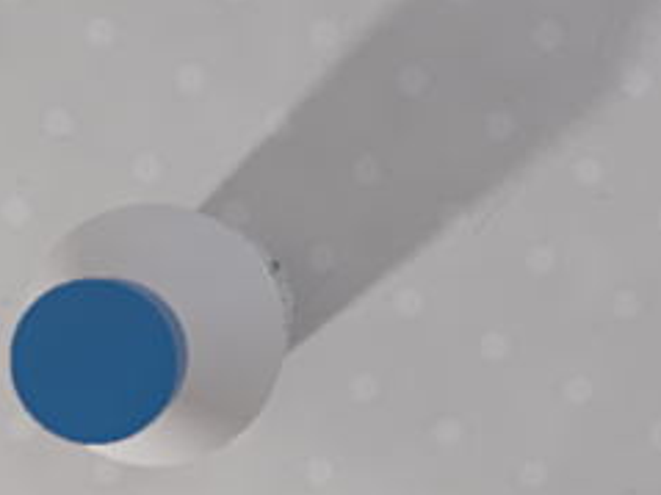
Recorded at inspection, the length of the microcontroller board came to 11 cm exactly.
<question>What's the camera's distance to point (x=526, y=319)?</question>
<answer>33.4 cm from the camera.</answer>
